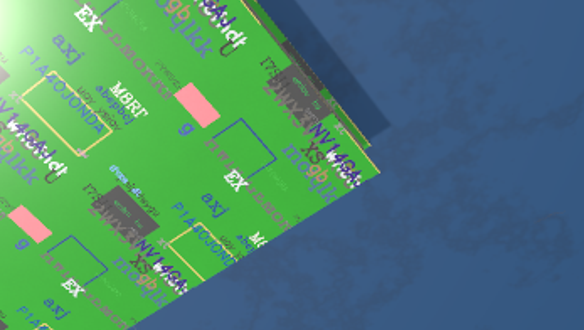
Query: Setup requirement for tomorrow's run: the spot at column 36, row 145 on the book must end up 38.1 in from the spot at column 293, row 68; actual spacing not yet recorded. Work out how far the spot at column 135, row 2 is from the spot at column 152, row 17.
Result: 0.2 in
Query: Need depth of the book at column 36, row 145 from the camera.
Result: 9.8 in
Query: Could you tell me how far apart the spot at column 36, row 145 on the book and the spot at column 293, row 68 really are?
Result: 2.9 in
